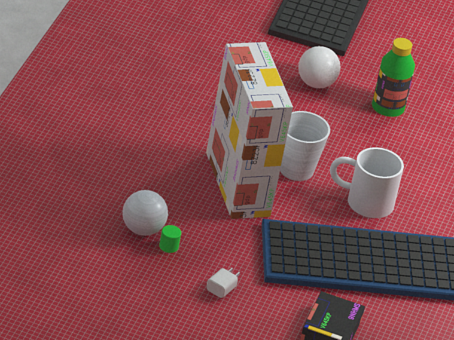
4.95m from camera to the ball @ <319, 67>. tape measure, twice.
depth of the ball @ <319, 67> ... 4.95m.
